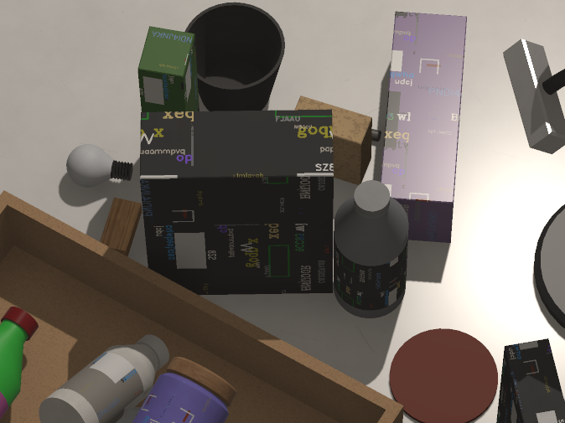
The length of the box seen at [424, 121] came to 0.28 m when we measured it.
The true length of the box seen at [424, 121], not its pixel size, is 0.28 m.
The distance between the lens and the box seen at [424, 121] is 3.88 m.
